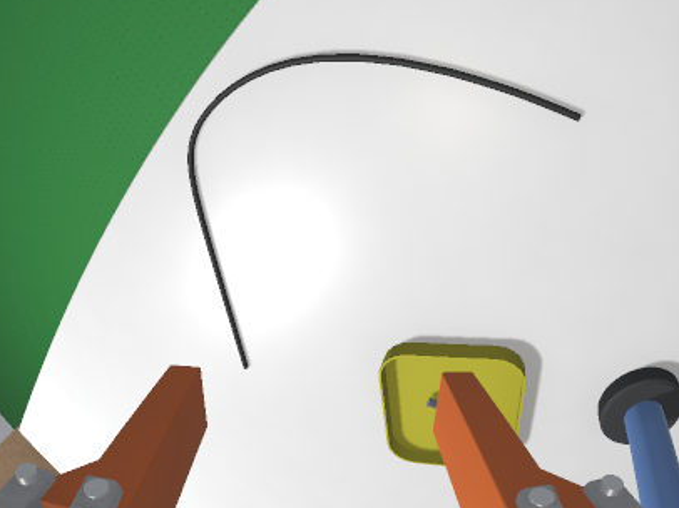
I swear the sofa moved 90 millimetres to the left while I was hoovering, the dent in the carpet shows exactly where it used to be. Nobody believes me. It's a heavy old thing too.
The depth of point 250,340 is 464 millimetres.
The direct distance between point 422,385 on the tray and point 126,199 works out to 366 millimetres.
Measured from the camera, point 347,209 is 360 millimetres away.
